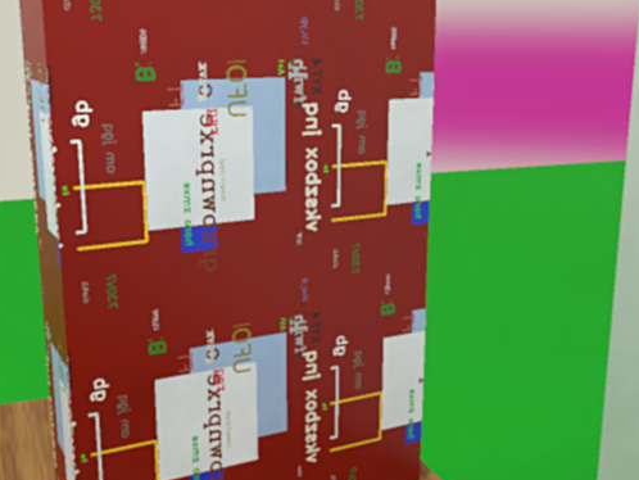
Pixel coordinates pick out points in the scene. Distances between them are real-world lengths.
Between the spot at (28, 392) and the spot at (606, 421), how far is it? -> 176cm
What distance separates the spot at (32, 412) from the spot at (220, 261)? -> 24cm
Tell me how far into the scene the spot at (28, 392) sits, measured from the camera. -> 222cm
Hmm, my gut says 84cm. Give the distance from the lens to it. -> 222cm
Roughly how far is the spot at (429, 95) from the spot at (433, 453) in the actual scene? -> 160cm
